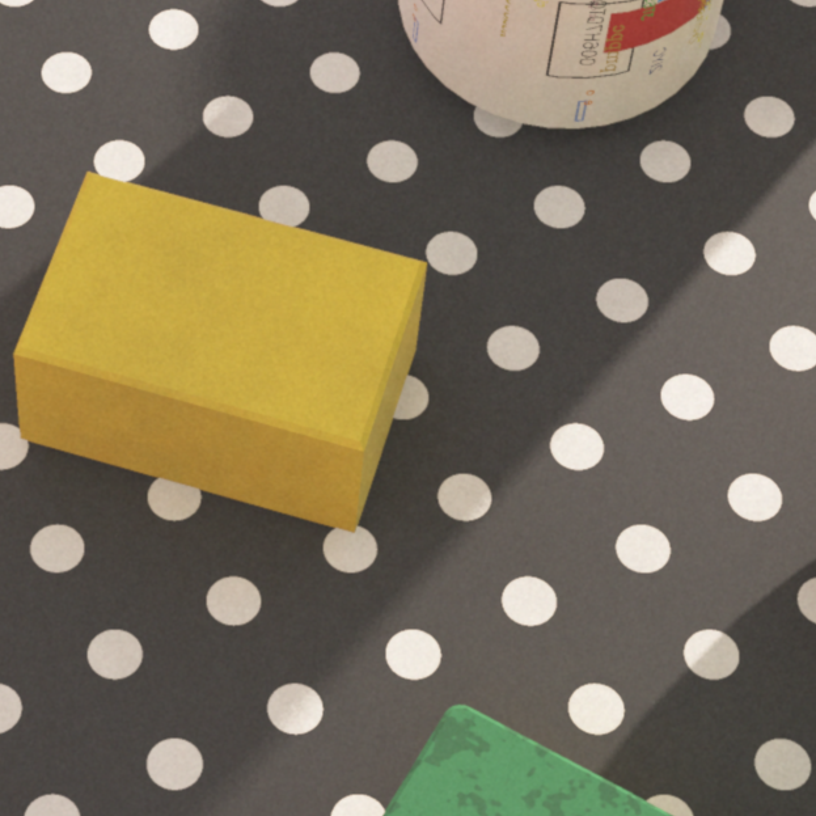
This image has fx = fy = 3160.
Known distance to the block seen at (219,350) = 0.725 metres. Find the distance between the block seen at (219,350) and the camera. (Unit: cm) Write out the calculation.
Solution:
Distance = 72.5 cm, as given
Answer: 72.5 cm
